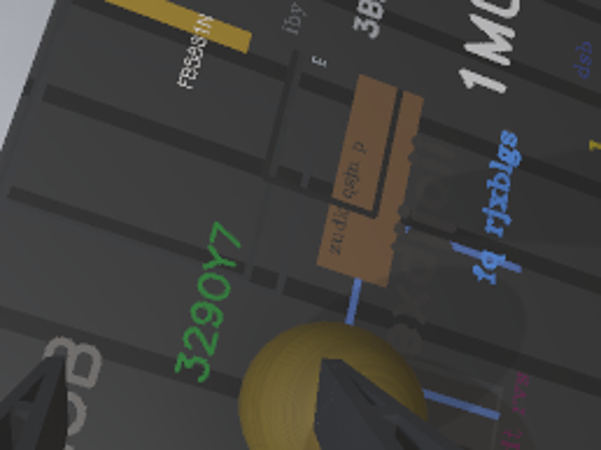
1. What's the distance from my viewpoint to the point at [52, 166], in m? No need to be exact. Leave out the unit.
0.24
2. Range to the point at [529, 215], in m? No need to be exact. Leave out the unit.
0.33
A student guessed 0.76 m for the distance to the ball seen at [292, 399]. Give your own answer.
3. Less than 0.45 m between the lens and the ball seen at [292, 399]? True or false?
true
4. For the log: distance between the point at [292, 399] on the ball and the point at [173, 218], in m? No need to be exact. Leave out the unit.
0.1
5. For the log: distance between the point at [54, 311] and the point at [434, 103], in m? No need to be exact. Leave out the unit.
0.21
